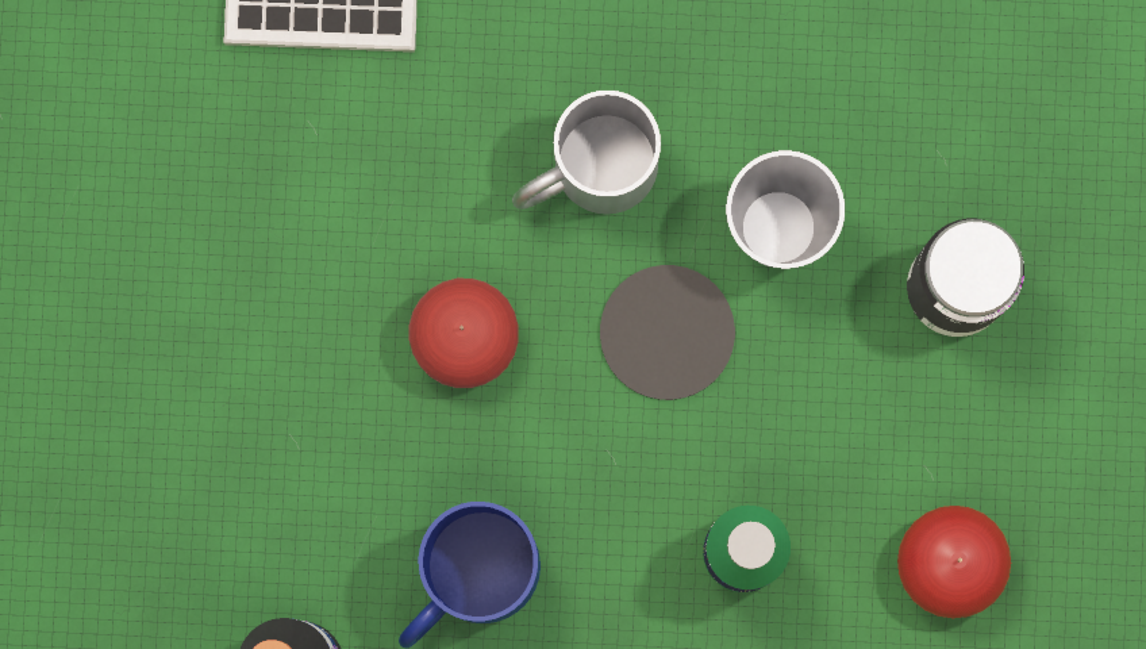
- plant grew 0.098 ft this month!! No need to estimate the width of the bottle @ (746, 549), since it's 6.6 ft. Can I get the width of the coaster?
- 0.3 ft.
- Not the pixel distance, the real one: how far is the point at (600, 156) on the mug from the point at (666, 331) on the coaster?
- 0.4 ft.
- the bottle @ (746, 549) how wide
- Roughly 0.2 ft. The 6.6 ft figure must have the wrong number or unit.
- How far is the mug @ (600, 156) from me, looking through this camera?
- 8.7 ft.
